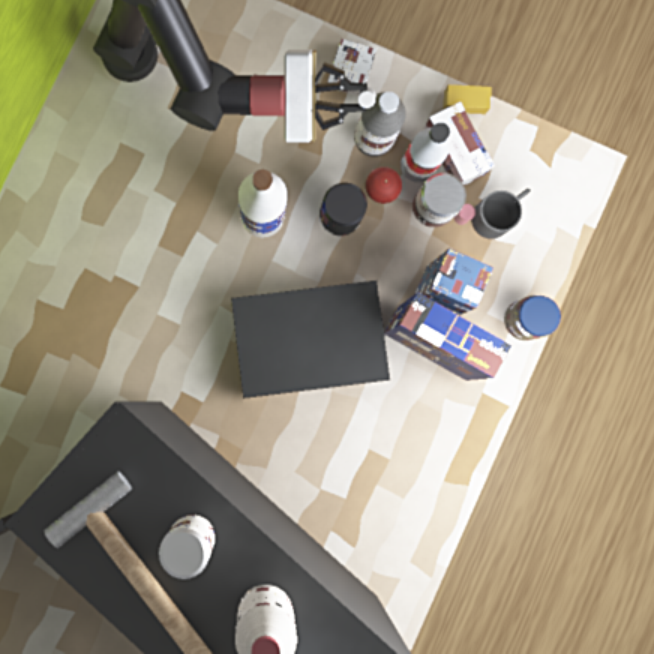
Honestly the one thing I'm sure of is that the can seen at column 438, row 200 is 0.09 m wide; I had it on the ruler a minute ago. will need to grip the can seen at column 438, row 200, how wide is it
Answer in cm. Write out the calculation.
Actual size ≈ 9.0 cm, as given
No estimate is needed, so the answer is 9.0 cm.
